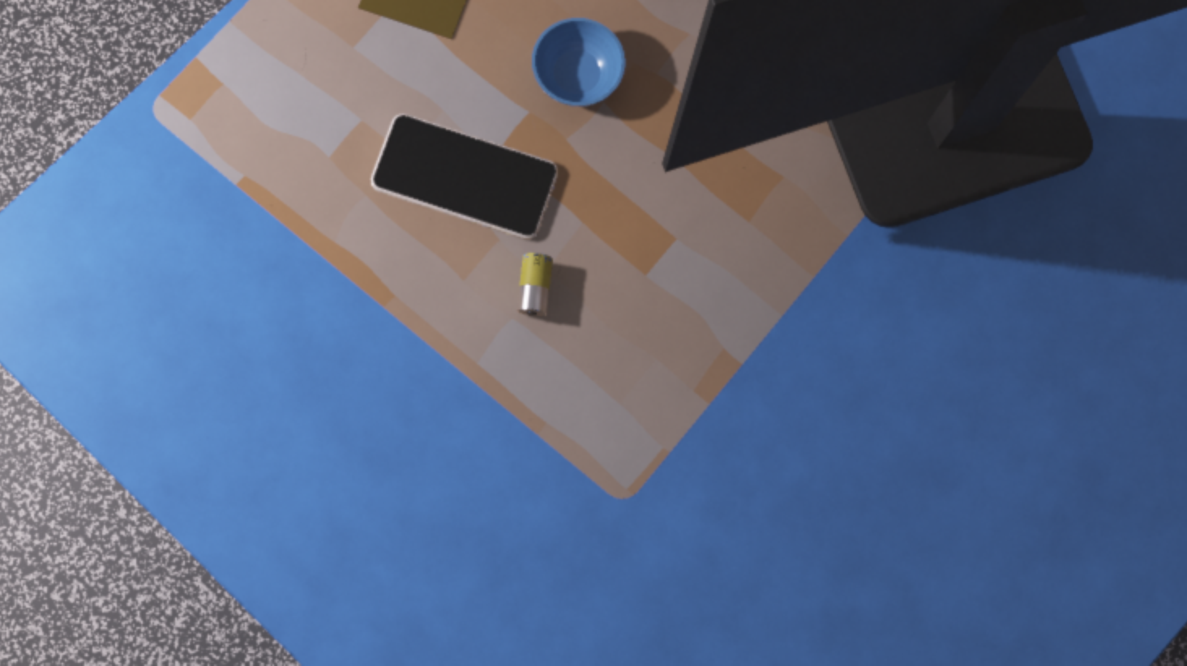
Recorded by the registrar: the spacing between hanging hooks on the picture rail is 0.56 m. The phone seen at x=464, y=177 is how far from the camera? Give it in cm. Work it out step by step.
Actual span: about 7.2 cm
Edges: (452, 214), (477, 138)
Apparent span = sqrt((477 - 452)^2 + (214 - 138)^2) = 80 px
Focal length: about 1870 px
Depth = focal length * actual span / apparent span = 1870 * 7.2 / 80 = 168.3 cm
